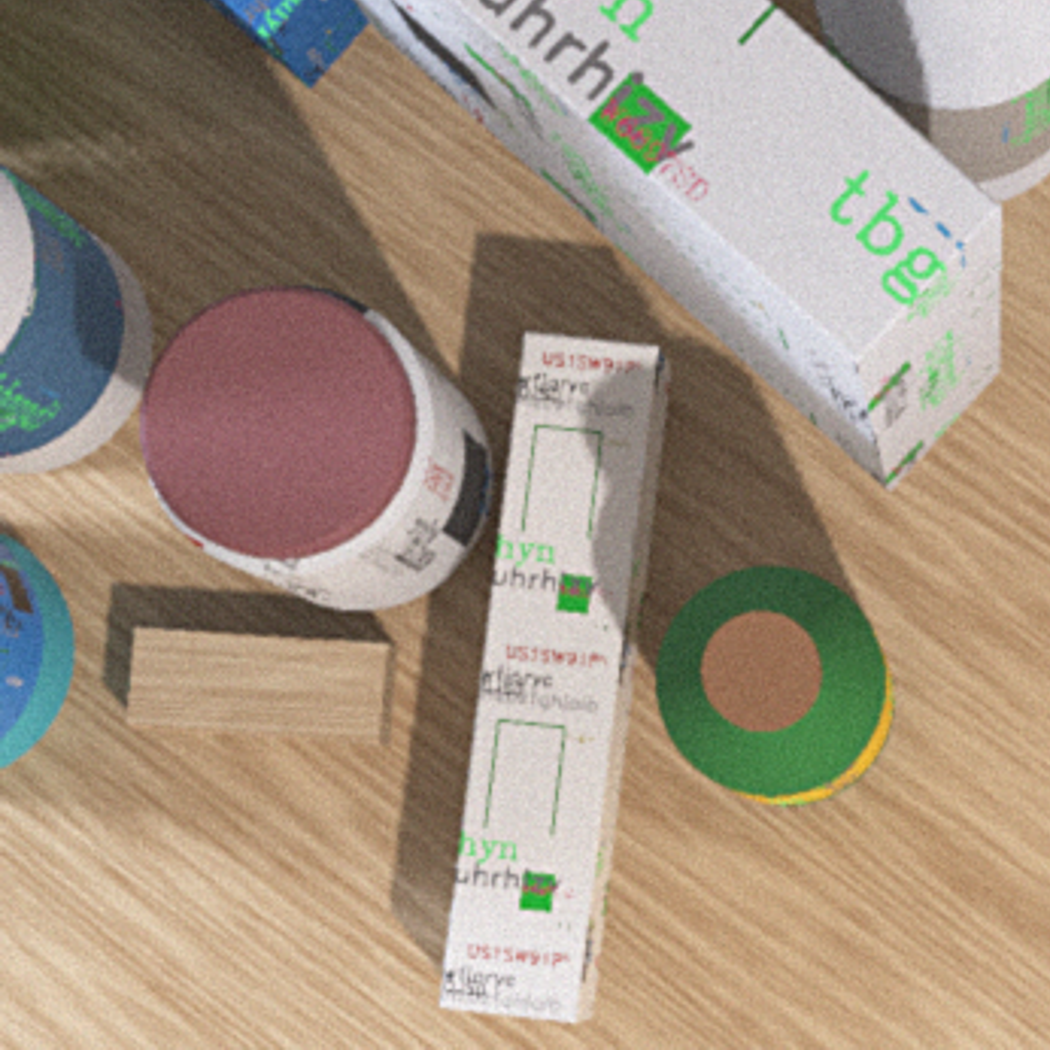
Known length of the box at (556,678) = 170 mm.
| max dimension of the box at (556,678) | 170 mm. |
